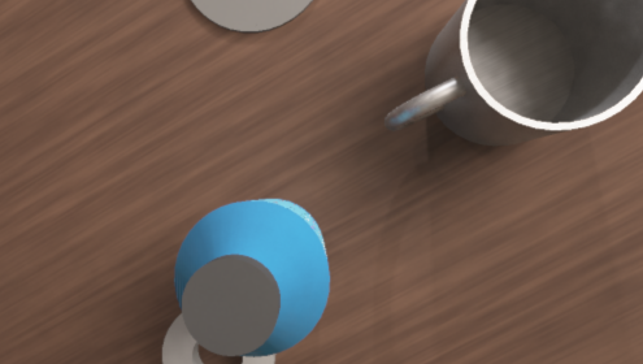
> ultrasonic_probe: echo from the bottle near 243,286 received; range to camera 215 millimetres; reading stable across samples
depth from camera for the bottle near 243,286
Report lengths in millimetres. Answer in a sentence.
The range from the camera to the bottle near 243,286 is 215 millimetres.
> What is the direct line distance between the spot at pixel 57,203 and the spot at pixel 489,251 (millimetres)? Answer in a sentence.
The 3D distance between the spot at pixel 57,203 and the spot at pixel 489,251 comes to 350 millimetres.
